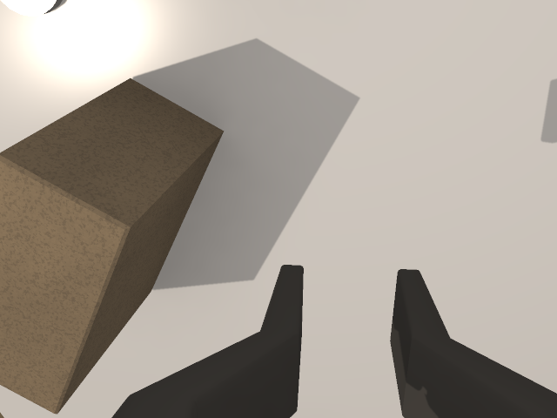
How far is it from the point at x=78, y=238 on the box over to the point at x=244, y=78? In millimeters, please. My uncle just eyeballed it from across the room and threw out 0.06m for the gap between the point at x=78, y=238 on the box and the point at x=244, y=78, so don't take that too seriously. 70 millimetres
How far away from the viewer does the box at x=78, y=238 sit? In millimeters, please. 137 millimetres
